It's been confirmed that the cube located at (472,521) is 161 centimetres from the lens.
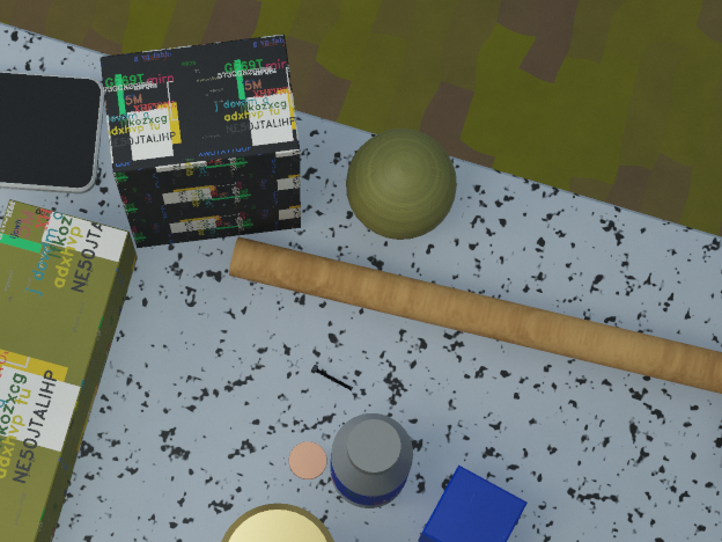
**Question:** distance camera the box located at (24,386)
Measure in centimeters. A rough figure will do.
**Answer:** About 160 centimetres

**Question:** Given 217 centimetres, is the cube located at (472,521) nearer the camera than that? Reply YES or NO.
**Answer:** YES

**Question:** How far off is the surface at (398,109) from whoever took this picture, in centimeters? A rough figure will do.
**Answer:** About 278 centimetres

